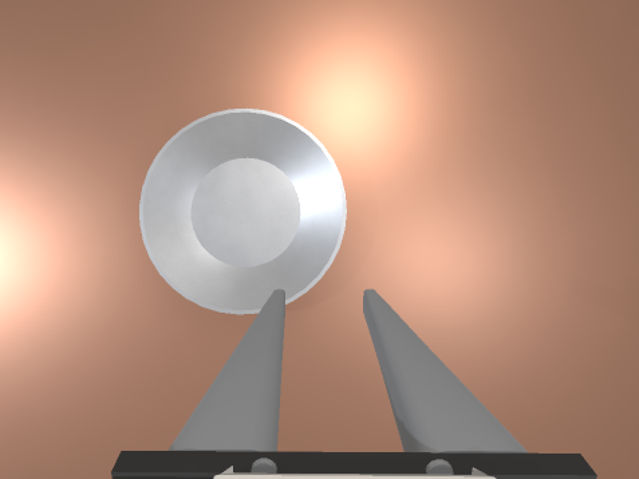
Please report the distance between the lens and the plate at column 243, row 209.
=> approximately 33.4 centimetres
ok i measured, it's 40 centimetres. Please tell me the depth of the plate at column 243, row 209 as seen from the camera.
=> 40 centimetres
